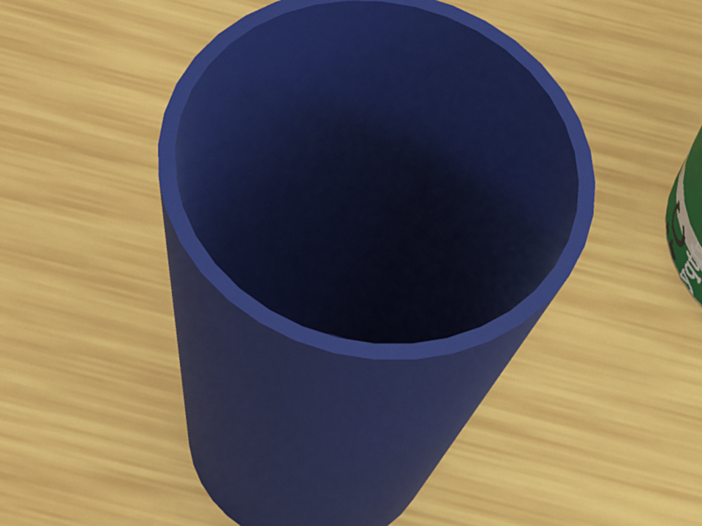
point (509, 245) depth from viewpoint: 398 mm
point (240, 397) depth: 376 mm
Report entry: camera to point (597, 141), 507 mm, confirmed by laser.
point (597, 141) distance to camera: 507 mm
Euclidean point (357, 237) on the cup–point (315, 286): 21 mm
